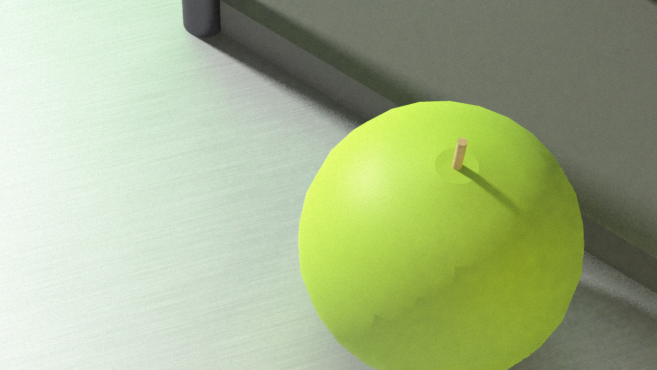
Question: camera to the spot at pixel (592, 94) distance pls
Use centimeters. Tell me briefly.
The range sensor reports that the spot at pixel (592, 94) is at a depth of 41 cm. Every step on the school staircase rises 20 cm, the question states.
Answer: In camera coordinates, the spot at pixel (592, 94) has a depth of 41 cm.

